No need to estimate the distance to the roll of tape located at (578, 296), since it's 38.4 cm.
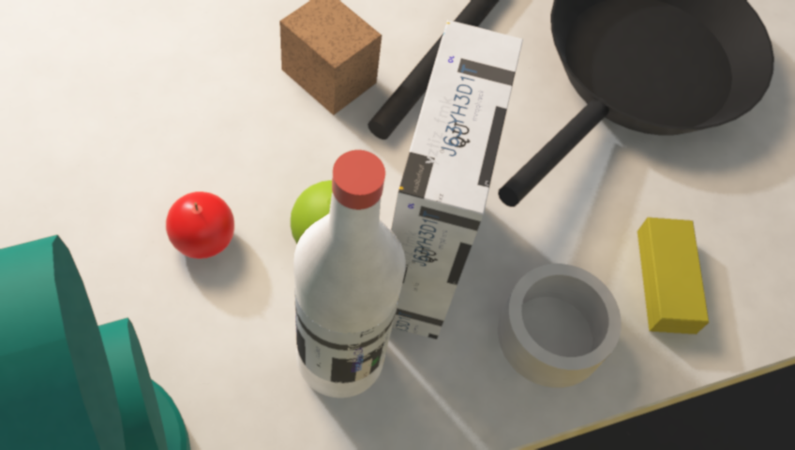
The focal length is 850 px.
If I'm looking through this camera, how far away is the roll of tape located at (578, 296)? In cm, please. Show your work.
Distance = 38.4 cm (your figure)
Answer: 38.4 cm
